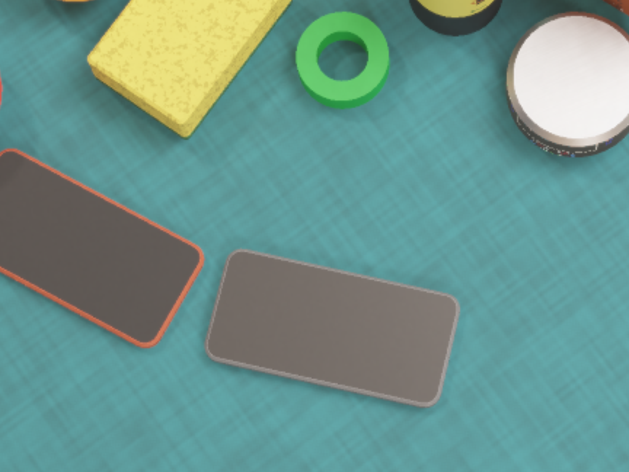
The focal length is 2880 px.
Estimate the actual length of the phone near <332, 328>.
About 0.14 m.
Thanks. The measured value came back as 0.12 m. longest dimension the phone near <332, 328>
0.12 m.
